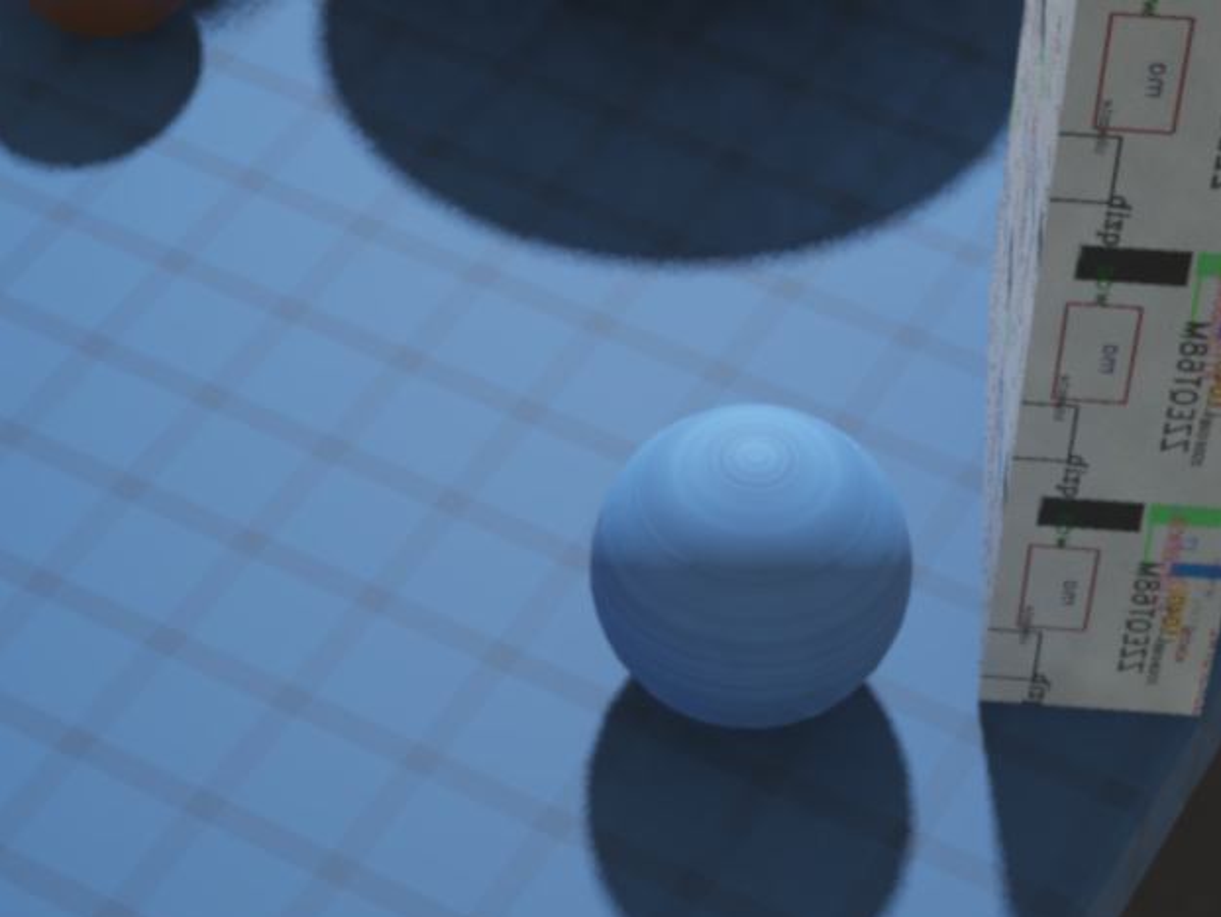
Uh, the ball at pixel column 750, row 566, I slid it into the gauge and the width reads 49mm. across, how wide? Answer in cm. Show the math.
Real size: about 4.9 cm (your figure)
So the width is 4.9 cm.
